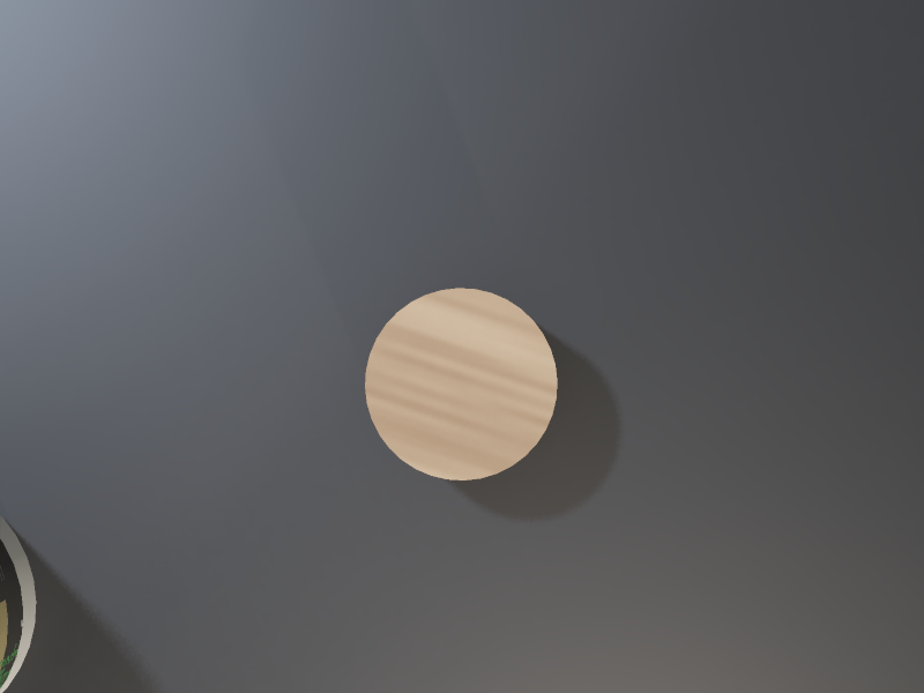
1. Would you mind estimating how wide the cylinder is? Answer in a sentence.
Width-wise, the cylinder comes in at 39 millimetres.
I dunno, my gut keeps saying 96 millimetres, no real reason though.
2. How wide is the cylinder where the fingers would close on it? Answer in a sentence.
Measured across, the cylinder comes to 39 millimetres.
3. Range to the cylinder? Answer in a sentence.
The distance between the lens and the cylinder is 455 millimetres.
